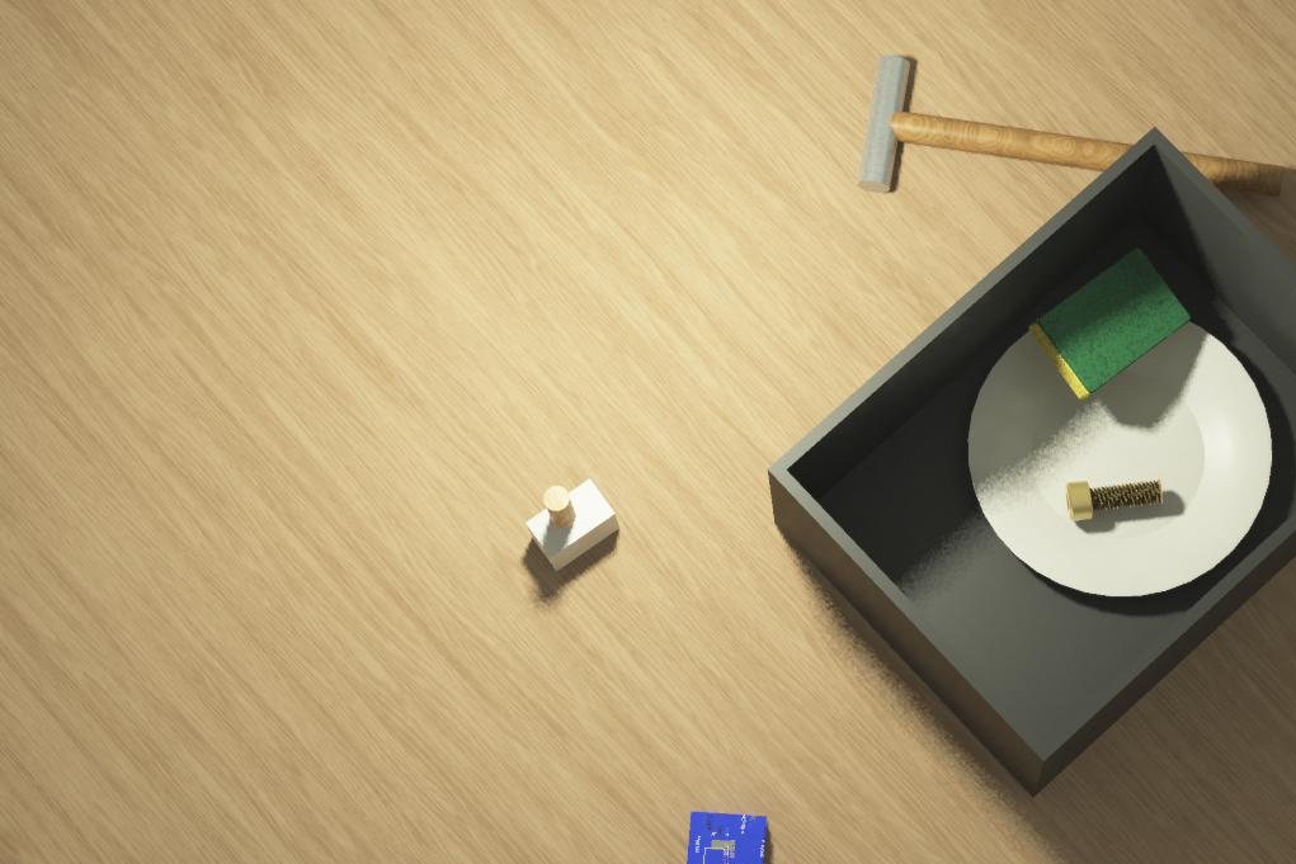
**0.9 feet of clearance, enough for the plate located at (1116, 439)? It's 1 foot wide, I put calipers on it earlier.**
no

